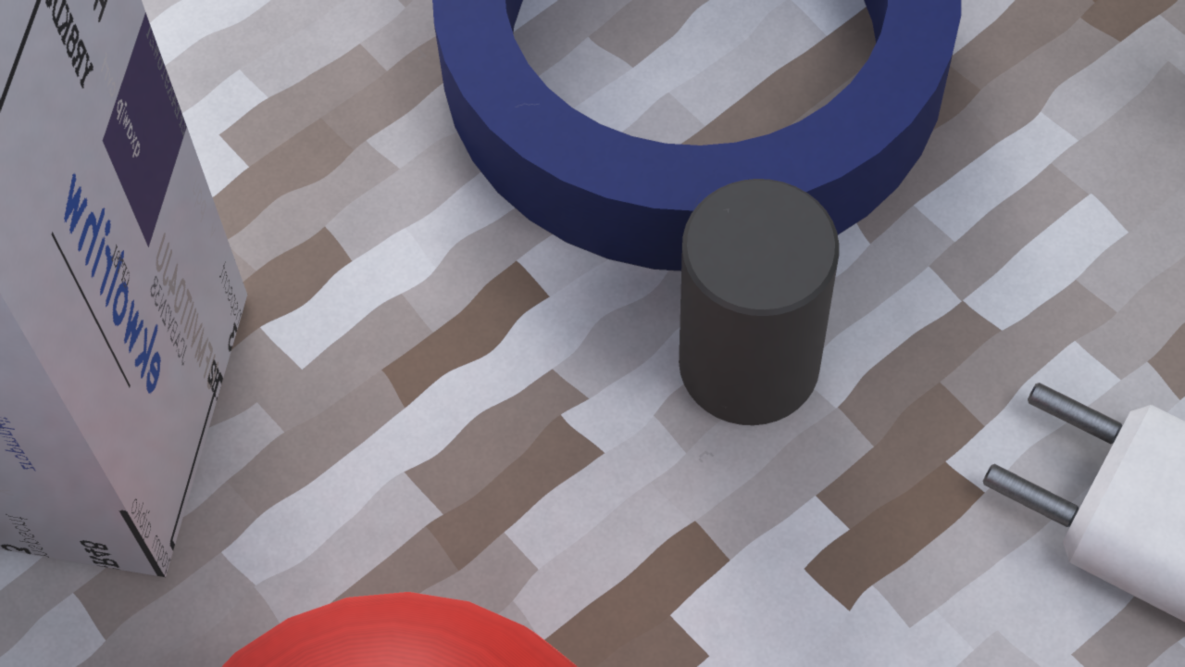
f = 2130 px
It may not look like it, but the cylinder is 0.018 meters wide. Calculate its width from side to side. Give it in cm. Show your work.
True size = 1.8 cm (your figure)
So the width is 1.8 cm.
